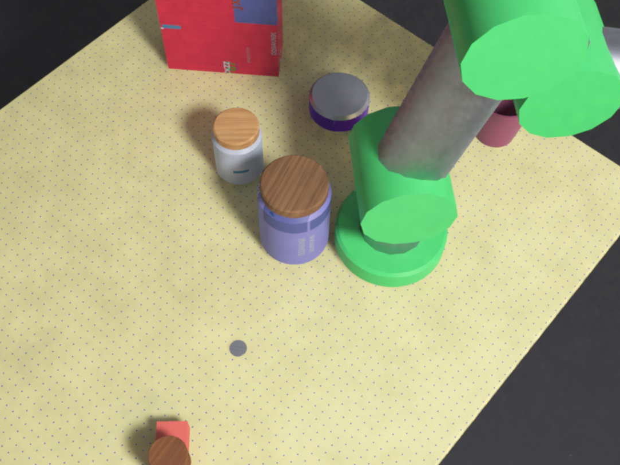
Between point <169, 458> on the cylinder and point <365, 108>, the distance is 54.3 cm.
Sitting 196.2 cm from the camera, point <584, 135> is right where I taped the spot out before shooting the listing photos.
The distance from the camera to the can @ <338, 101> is 116.5 cm.
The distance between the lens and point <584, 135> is 196.2 cm.
